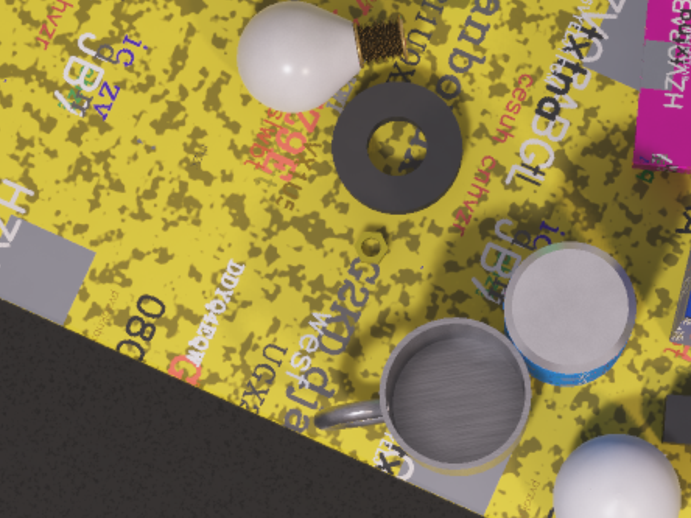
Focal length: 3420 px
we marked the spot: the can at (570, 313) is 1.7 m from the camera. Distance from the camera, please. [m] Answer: 1.7 m
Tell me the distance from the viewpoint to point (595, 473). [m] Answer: 1.75 m
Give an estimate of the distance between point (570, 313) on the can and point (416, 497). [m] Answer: 1.04 m
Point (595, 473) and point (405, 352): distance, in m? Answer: 0.12 m
